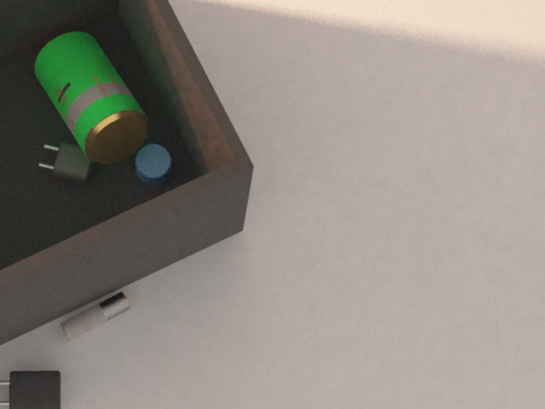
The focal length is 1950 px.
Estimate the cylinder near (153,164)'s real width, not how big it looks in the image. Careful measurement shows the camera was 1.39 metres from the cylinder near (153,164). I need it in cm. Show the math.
Distance from the camera = 139.0 cm (your figure)
Edges: (135, 164), (170, 164)
Apparent size = 170 − 135 = 35 px
Actual size = distance from the camera × apparent size ÷ focal length = 139.0 × 35 ÷ 1950 = 2.5 cm
